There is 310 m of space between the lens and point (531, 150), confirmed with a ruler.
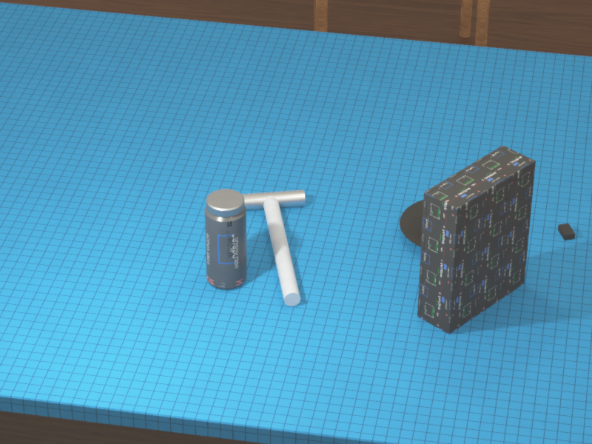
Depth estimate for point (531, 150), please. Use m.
About 3.17 m, going by the photo. Is 310 m a typo?
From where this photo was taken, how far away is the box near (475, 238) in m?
roughly 2.7 m
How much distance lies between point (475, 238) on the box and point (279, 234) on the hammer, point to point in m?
roughly 0.36 m
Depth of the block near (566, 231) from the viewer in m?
roughly 2.96 m
